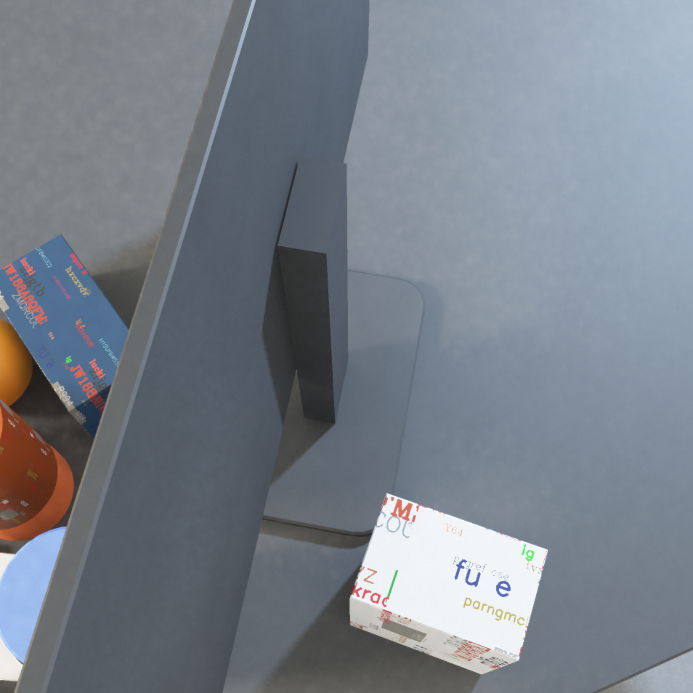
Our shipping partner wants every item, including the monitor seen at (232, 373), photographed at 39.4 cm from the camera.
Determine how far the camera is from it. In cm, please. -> Approx. 38.9 cm.
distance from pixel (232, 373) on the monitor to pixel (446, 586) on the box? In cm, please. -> Approx. 19.9 cm.
